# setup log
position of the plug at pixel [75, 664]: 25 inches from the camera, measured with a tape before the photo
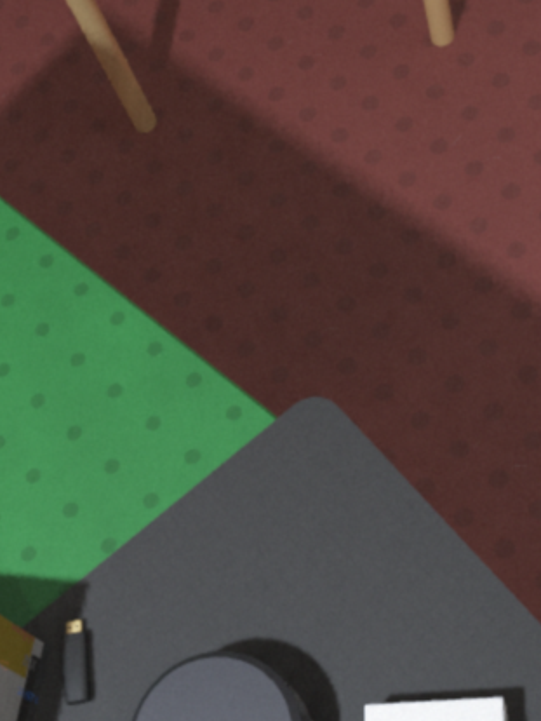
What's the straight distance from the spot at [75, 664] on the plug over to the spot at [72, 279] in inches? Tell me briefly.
Straight line: 9.4 inches.
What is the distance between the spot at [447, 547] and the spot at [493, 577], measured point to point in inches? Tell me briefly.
I get 1.1 inches.
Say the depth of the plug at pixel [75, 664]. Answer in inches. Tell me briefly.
25 inches, as you mentioned.
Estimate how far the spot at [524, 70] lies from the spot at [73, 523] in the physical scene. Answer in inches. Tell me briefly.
Straight line: 41.4 inches.
